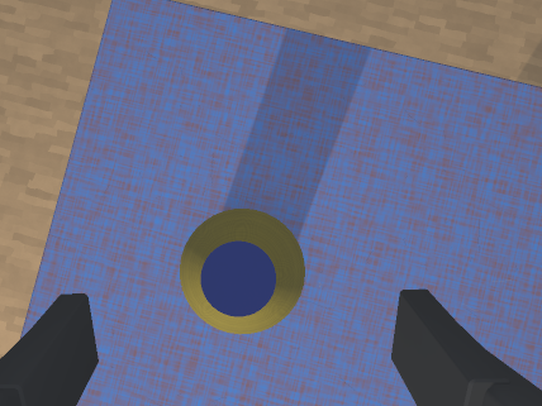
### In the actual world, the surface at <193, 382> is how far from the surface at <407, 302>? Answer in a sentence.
I get 0.272 m.

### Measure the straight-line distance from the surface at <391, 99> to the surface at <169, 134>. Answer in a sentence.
I get 0.193 m.

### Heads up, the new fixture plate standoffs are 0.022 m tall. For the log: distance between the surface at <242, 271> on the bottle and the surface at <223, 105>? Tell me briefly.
Looks like 0.227 m.

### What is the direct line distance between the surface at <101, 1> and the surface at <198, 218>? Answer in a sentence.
My estimate is 1.307 m.

